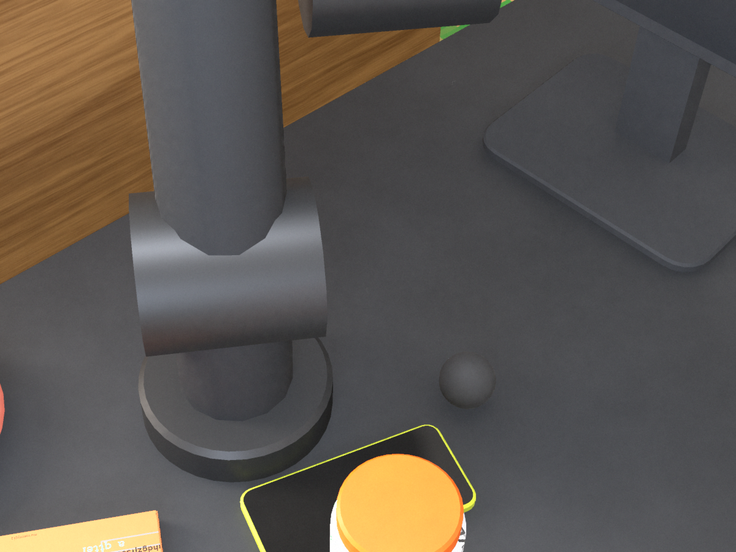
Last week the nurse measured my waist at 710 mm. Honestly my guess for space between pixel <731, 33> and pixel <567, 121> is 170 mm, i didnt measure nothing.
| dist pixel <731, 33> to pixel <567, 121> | 191 mm |
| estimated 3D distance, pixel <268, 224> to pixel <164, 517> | 224 mm |
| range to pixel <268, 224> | 752 mm |
